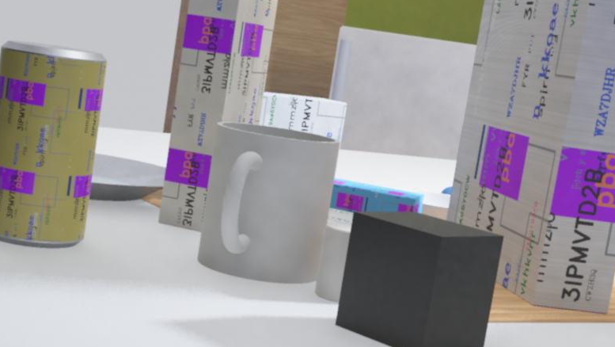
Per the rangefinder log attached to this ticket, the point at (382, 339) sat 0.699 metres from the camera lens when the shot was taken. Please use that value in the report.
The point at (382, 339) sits 0.699 metres from the camera.
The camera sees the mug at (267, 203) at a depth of 0.812 metres.
